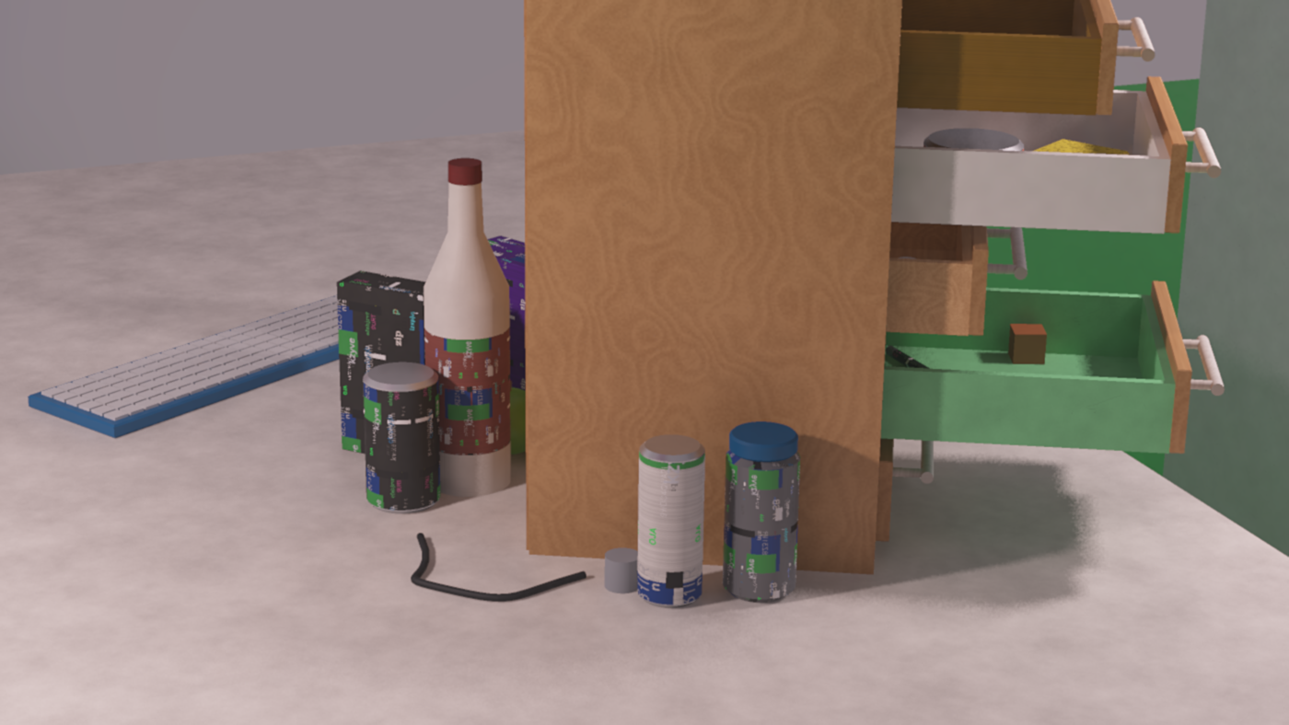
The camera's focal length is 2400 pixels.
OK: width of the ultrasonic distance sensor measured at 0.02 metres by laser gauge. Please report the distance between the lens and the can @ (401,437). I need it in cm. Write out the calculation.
True size: about 13.2 cm
Endpoints: (400, 362), (404, 512)
Size in the image = sqrt((404 - 400)^2 + (512 - 362)^2) = 150 px
Distance = focal length * true size / size in the image = 2400 * 13.2 / 150 = 211.2 cm
